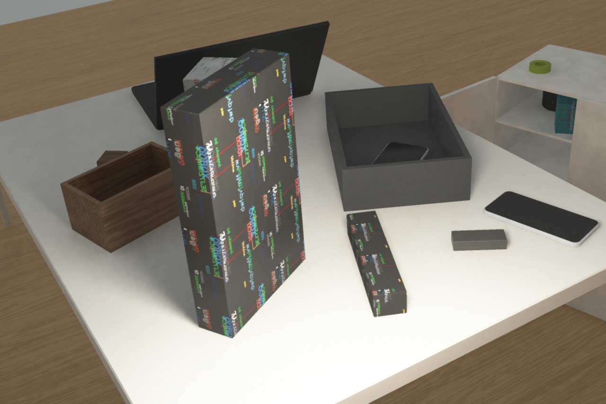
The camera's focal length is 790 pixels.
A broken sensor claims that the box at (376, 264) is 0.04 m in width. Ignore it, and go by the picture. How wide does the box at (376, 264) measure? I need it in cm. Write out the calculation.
Distance from the camera ≈ 106.8 cm
Edge pixels: (359, 269), (393, 258)
Apparent size = √((393 - 359)² + (269 - 258)²) = 36 px
Actual size = distance from the camera · apparent size / focal length = 106.8 · 36 / 790 = 4.9 cm
